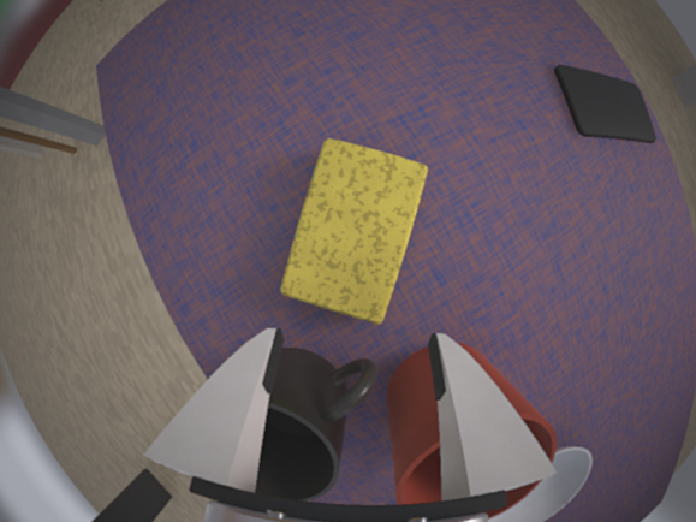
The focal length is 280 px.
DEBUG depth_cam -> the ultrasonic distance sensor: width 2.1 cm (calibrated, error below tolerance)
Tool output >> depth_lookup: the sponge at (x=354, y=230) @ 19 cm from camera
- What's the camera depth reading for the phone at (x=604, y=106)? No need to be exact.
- Approx. 18 cm
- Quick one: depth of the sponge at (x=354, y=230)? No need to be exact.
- 19 cm
